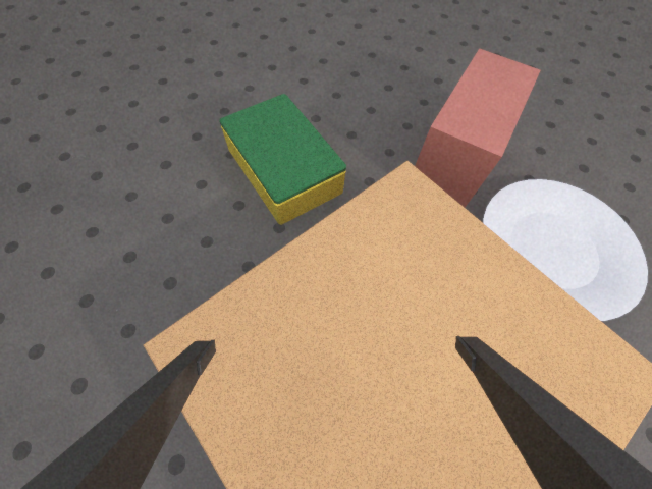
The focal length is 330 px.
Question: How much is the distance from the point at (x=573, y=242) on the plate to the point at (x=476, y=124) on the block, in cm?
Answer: 14.9

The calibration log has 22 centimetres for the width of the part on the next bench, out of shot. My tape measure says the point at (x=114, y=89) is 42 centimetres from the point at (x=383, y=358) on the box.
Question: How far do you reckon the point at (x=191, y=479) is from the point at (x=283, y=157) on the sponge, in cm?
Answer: 24.9

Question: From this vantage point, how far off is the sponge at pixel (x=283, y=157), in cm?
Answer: 29.2

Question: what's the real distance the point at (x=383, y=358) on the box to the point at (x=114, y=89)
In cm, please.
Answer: 42

